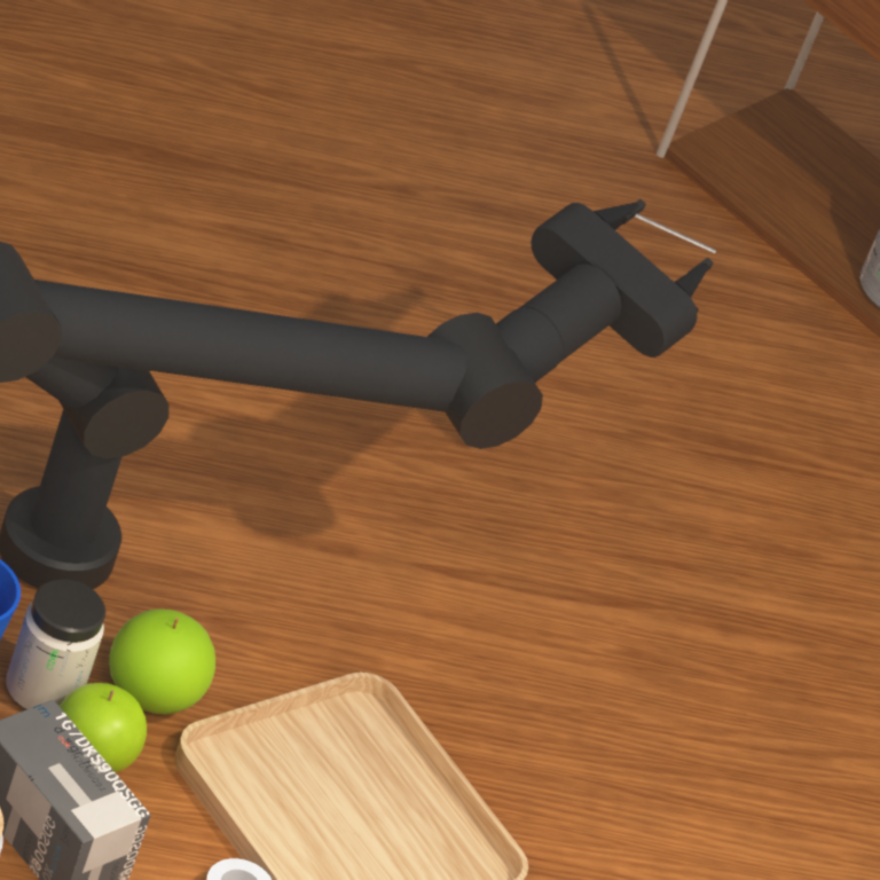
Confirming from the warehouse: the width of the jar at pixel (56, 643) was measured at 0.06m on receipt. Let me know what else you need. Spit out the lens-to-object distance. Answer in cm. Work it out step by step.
True span ≈ 6.0 cm (from the question)
Opposite edges: (20, 635), (94, 658)
Span in pixels = sqrt((94 - 20)^2 + (658 - 635)^2) = 77 px
Focal length ≈ 4540 px
Depth = focal length * true span / span in pixels = 4540 * 6.0 / 77 = 353.8 cm
